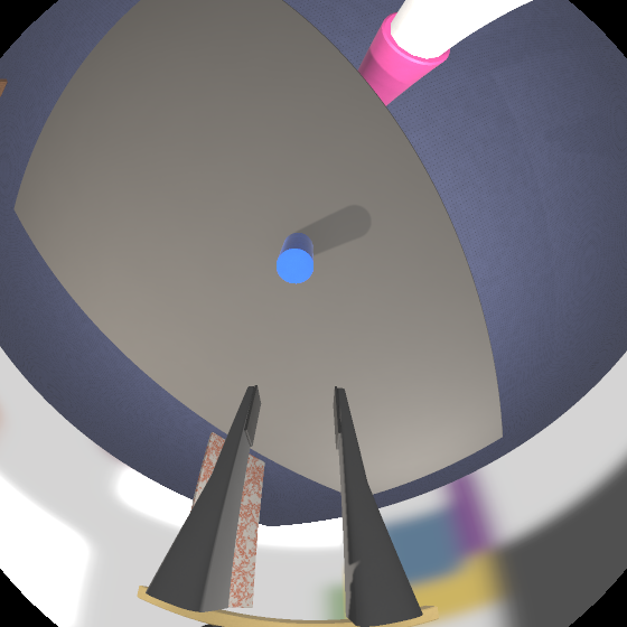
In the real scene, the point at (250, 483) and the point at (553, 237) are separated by 124.8 in, point to point.
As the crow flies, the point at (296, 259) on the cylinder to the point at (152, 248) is 8.9 in.
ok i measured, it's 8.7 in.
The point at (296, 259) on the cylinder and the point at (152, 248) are 8.7 in apart.
